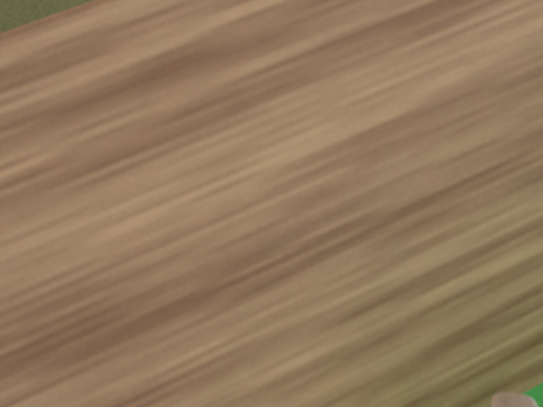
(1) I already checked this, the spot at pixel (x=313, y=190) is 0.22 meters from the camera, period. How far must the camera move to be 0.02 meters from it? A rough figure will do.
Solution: 0.2 meters
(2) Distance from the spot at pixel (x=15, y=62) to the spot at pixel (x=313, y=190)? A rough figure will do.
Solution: 0.09 meters
